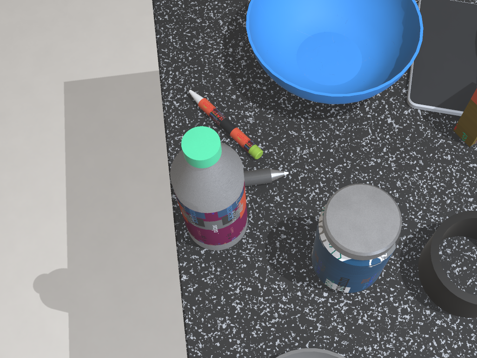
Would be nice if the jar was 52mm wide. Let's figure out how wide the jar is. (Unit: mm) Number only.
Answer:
68
